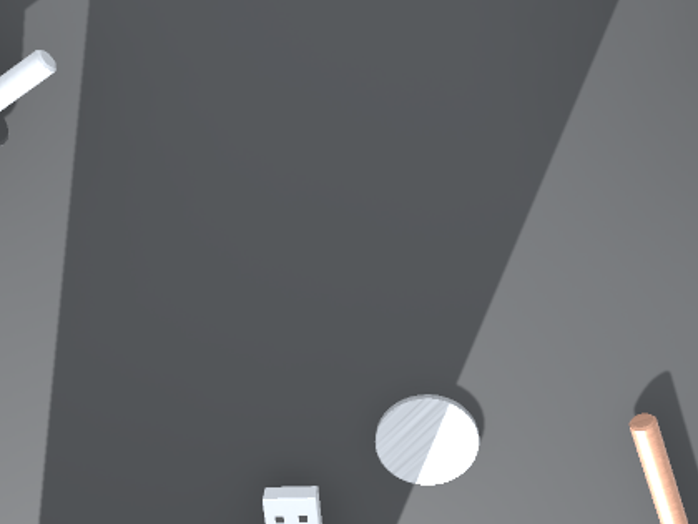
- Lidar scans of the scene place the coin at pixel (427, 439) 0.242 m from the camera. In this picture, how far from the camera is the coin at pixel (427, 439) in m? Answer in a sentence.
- Along the camera's viewing axis, the coin at pixel (427, 439) is 0.242 m out.
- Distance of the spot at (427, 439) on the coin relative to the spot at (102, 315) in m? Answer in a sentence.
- The straight-line distance between the spot at (427, 439) on the coin and the spot at (102, 315) is 0.099 m.
